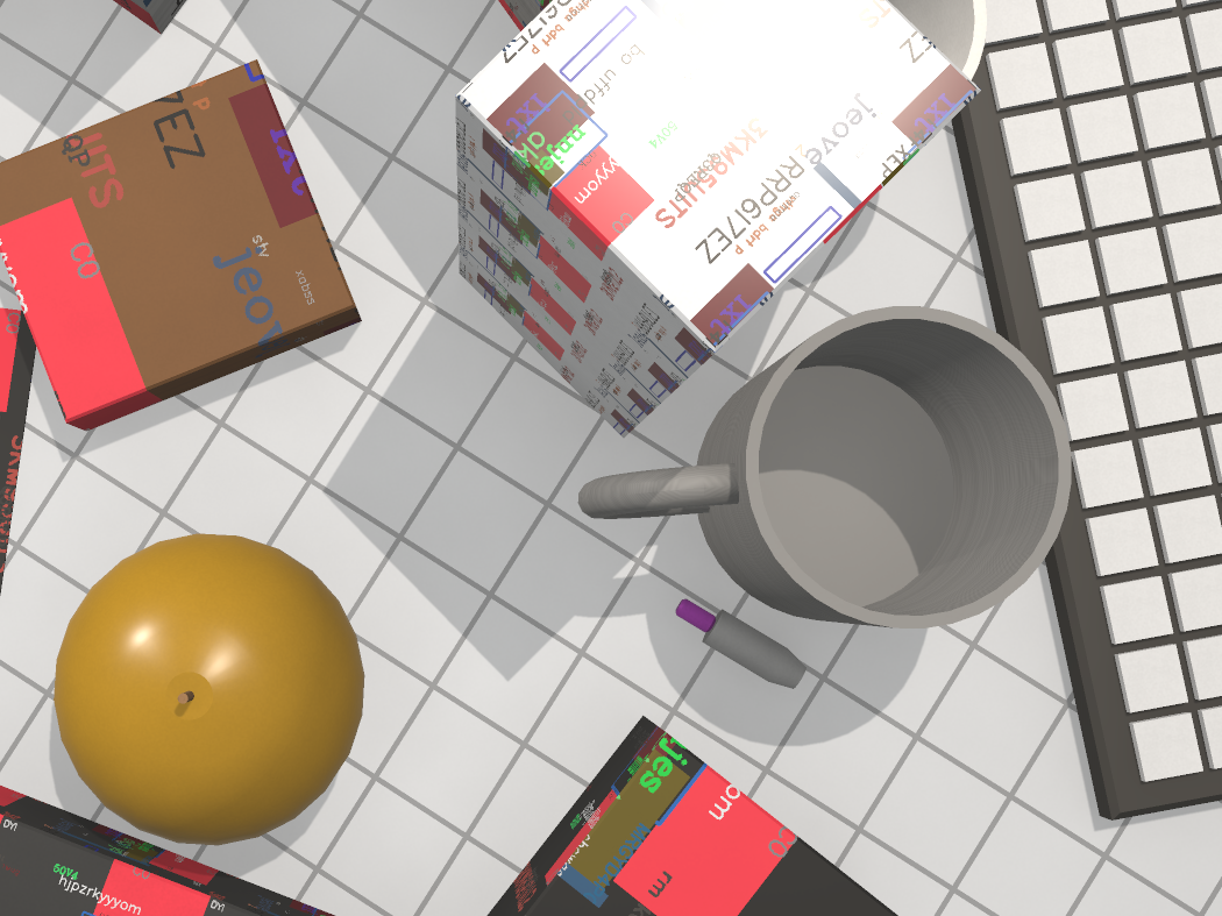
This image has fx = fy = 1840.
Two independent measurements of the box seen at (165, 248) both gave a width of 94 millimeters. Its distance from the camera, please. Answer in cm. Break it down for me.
Actual span = 9.4 cm (from the question)
Edges: (21, 305), (309, 190)
Span in pixels = √((309 − 21)² + (305 − 190)²) = 310 px
Distance from the camera = focal length × actual span ÷ span in pixels = 1840 × 9.4 ÷ 310 = 55.8 cm
